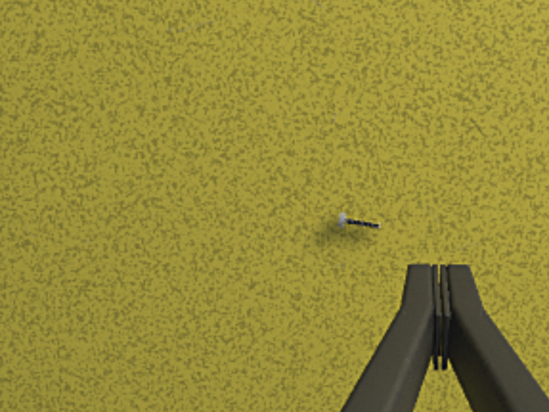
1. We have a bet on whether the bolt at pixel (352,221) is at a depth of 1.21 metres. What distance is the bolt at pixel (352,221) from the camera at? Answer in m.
0.28
